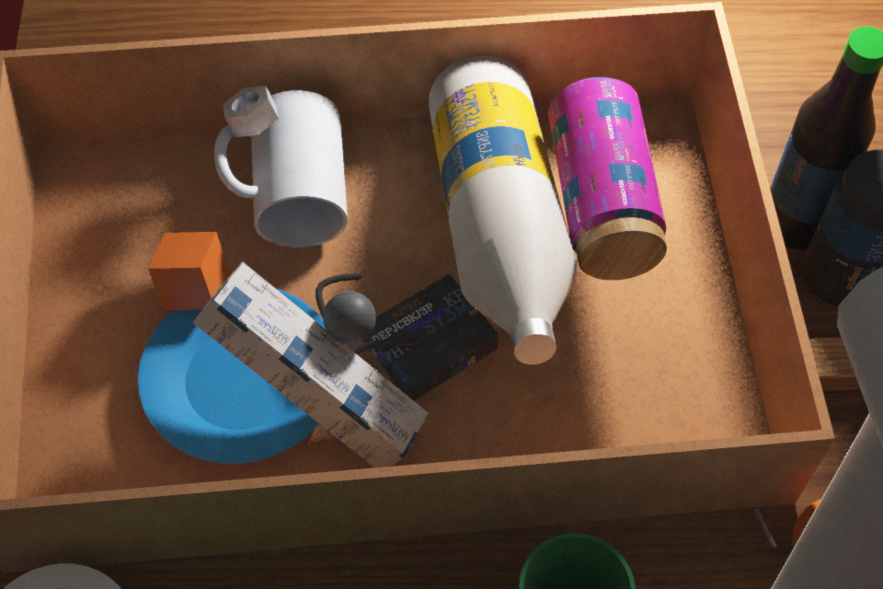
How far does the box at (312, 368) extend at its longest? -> Roughly 183 millimeters.
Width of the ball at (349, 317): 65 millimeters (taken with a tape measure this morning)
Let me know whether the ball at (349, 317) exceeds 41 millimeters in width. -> Yep.
